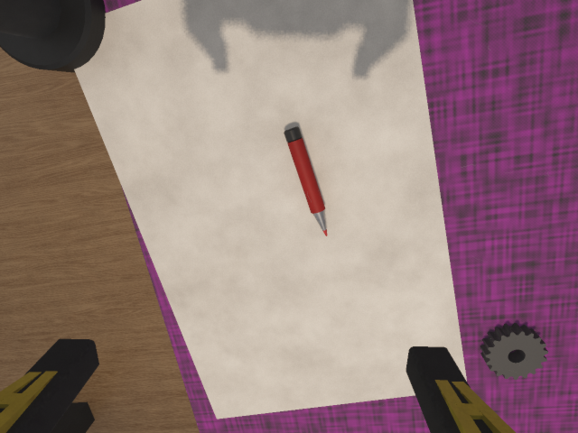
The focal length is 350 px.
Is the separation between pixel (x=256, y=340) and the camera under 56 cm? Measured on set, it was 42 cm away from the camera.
Yes.
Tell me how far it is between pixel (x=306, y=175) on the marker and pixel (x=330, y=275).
About 12 cm.
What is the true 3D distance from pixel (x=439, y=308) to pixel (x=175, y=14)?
About 39 cm.
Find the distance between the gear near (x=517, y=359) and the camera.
About 38 cm.
